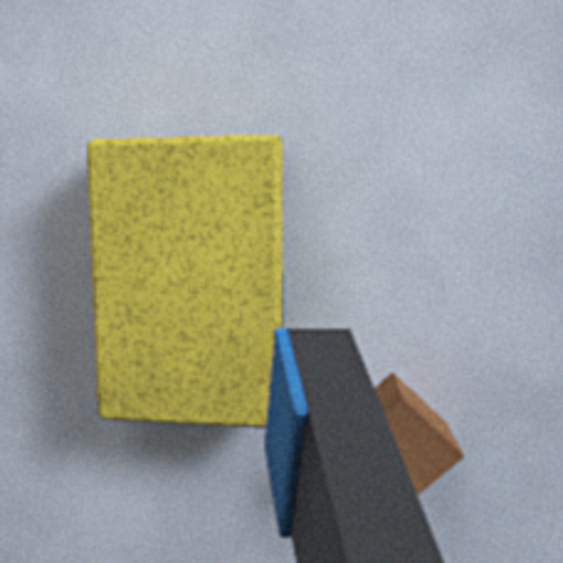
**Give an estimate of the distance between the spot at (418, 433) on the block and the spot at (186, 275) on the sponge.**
0.089 meters

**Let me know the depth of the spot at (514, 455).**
0.263 meters

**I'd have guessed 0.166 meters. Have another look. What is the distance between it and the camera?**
0.263 meters

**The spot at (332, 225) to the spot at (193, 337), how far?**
0.063 meters

